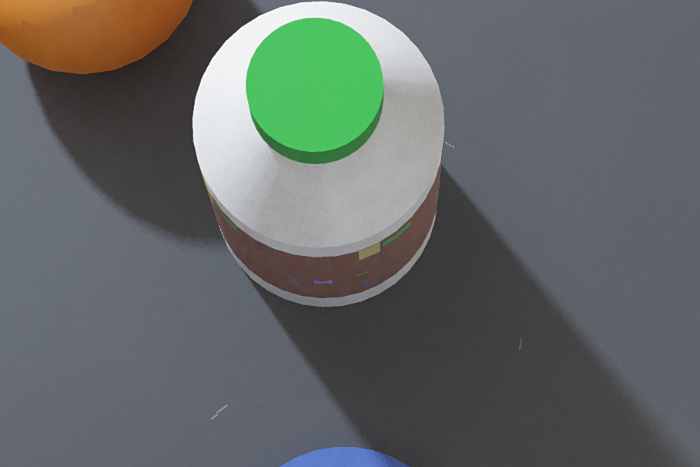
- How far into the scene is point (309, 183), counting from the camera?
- The depth is 608 mm.
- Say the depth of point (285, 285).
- The depth is 686 mm.
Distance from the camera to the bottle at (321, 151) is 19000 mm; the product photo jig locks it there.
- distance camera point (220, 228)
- 695 mm, roughly.
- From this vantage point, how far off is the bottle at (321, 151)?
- That 19000 mm doesn't fit this picture. I'd estimate 588 mm.
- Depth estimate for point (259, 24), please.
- 629 mm, roughly.
